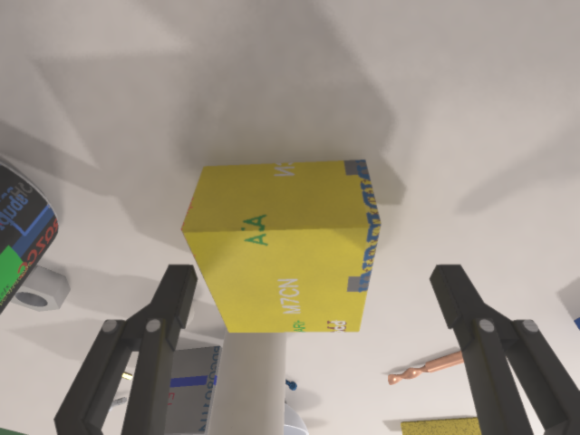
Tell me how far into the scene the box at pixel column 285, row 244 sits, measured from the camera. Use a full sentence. The z-distance from the camera to the box at pixel column 285, row 244 is 4.1 inches.
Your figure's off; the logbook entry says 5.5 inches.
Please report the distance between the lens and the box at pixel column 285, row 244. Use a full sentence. The box at pixel column 285, row 244 has a depth from the camera of 5.5 inches.
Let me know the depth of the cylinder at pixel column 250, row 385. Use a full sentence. The depth of the cylinder at pixel column 250, row 385 is 10 inches.
